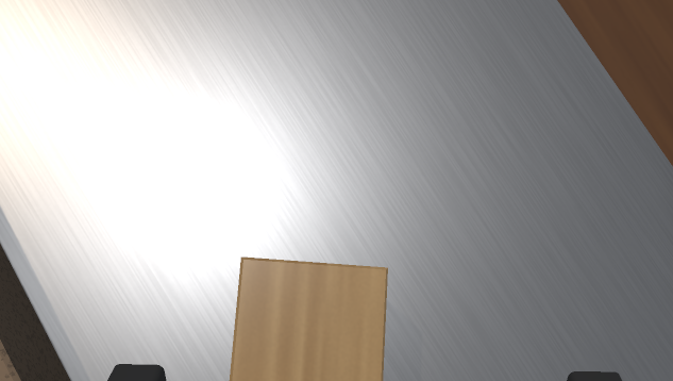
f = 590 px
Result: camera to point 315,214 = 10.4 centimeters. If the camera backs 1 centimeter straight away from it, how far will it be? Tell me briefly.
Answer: That comes to 11.4 centimeters.
